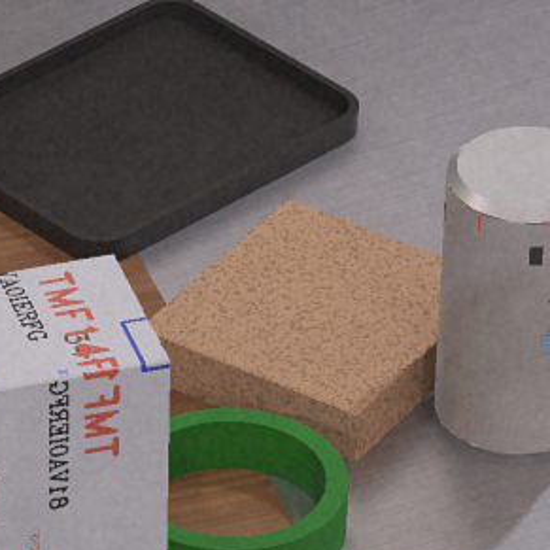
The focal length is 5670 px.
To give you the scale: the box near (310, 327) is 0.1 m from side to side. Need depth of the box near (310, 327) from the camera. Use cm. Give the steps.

Real size = 10.0 cm (from the question)
Edges: (197, 278), (434, 374)
Size in the image = sqrt((434 - 197)^2 + (374 - 278)^2) = 256 px
Depth = focal length * real size / size in the image = 5670 * 10.0 / 256 = 221.5 cm
